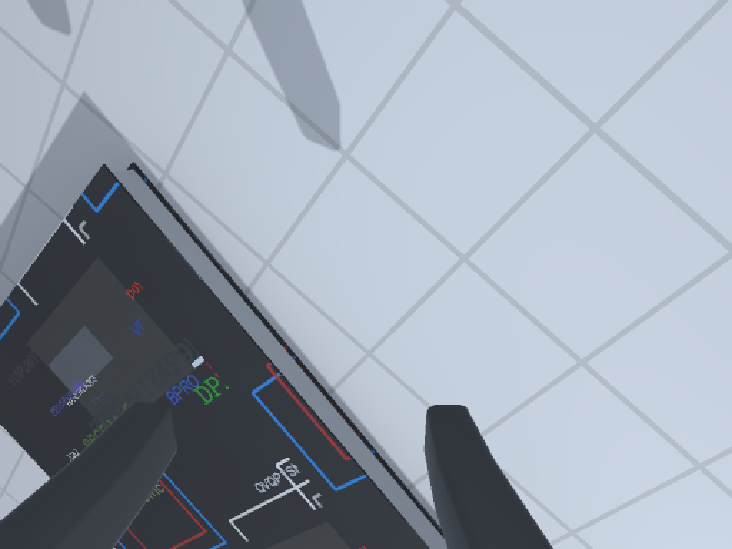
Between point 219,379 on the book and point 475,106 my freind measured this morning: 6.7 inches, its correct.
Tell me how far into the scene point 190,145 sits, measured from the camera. 7.4 inches.
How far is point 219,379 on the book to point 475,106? 6.7 inches.
